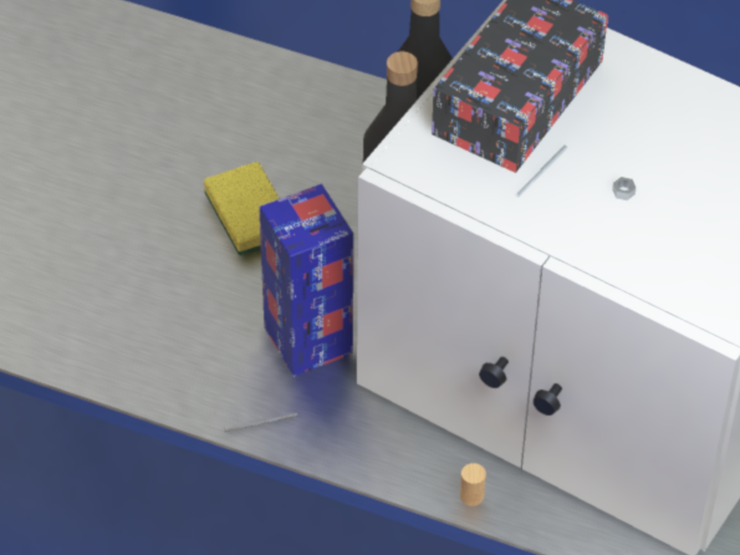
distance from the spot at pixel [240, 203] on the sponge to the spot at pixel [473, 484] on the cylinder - 0.45 metres
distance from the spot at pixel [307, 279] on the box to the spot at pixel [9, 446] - 1.04 metres
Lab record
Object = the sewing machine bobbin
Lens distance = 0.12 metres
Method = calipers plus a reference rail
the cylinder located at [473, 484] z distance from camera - 2.44 metres
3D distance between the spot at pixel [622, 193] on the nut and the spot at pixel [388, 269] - 0.25 metres
